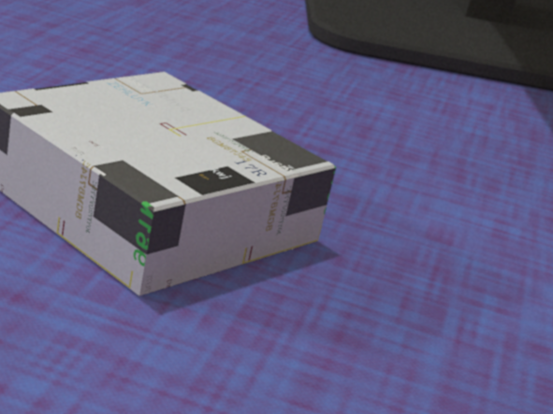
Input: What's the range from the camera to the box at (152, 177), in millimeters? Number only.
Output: 295
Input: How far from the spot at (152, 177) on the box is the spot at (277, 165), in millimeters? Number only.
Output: 43
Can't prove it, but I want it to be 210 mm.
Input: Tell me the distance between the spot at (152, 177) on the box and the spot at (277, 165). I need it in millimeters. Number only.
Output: 43
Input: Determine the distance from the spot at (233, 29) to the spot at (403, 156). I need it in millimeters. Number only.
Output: 149
